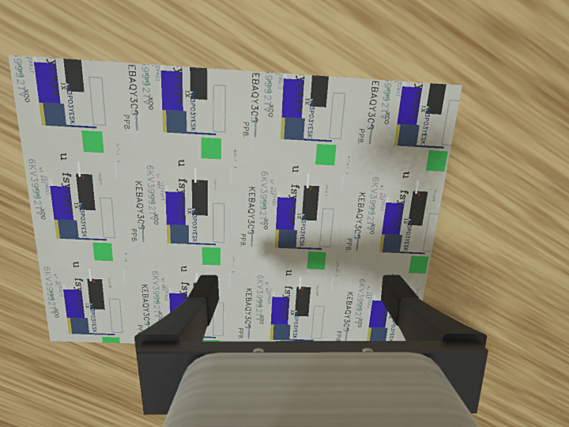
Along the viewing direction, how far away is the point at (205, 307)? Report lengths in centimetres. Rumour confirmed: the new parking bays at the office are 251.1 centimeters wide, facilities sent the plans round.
about 13.9 centimeters
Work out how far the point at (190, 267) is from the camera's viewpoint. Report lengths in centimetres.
about 24 centimeters
